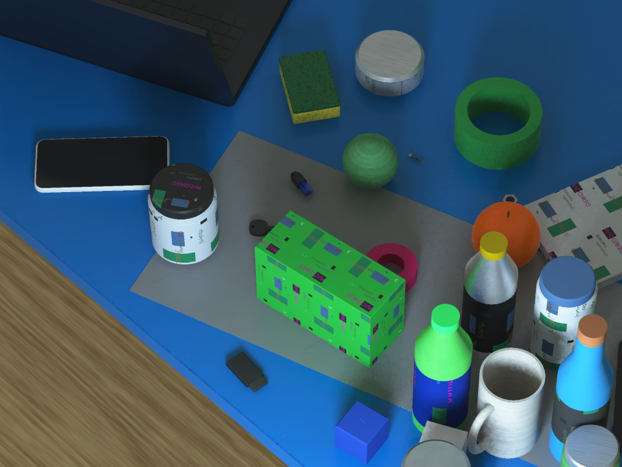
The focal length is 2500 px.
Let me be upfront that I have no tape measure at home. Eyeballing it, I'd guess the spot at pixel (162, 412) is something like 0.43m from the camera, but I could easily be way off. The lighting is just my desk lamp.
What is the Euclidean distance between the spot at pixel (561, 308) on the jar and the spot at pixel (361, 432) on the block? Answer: 0.26m
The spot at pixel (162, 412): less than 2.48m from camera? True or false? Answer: False
